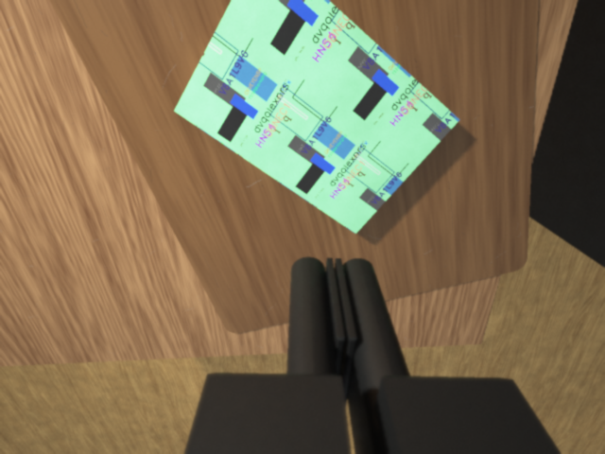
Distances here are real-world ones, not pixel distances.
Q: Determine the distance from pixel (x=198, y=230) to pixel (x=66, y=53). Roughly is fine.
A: about 19 centimetres
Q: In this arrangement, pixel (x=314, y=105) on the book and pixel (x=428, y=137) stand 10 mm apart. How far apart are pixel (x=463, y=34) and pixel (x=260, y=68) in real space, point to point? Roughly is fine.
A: about 17 centimetres
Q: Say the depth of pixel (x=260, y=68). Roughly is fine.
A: about 25 centimetres
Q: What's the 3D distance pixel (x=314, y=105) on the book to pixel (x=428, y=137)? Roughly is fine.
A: 10 mm can't be right. It looks like about 10 centimetres.
